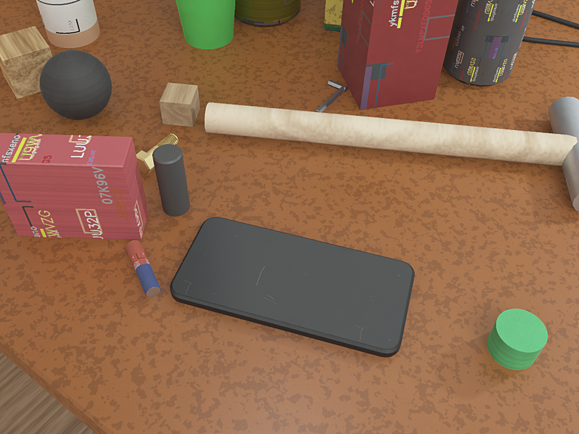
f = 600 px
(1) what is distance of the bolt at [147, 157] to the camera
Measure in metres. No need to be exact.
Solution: 0.46 meters
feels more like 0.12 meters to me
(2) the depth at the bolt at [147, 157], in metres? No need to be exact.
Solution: 0.46 meters
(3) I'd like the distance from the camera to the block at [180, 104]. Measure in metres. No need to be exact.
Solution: 0.49 meters
